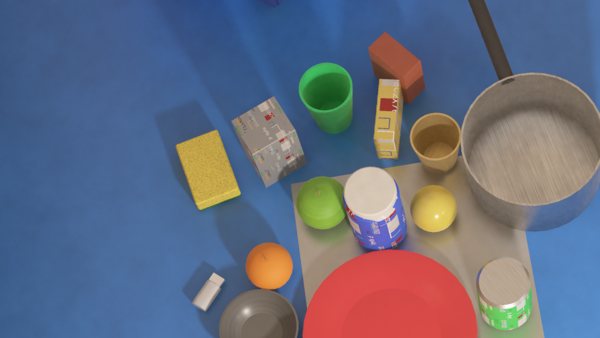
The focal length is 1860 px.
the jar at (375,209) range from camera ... 2.54 m
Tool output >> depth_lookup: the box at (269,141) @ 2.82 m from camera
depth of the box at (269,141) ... 2.82 m
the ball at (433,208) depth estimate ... 2.82 m
